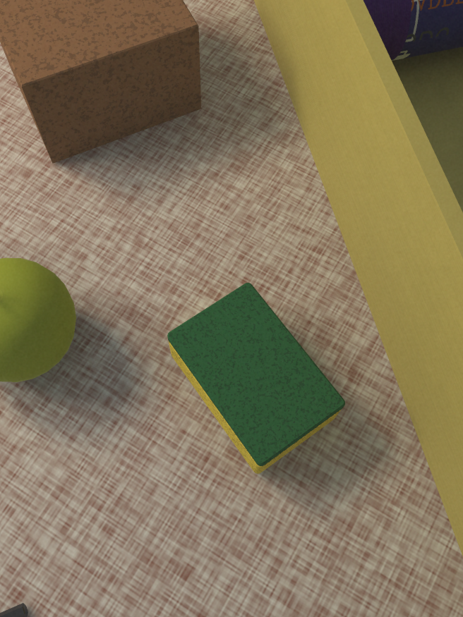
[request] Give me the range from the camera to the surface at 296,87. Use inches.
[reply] Depth: 16.4 inches.
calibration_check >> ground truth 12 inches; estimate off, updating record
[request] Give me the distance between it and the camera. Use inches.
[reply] That's 12 inches.
